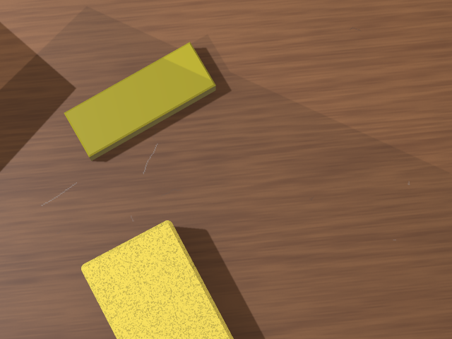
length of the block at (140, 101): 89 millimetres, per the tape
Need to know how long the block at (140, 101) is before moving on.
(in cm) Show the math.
Physical size = 8.9 cm (your figure)
So the length is 8.9 cm.
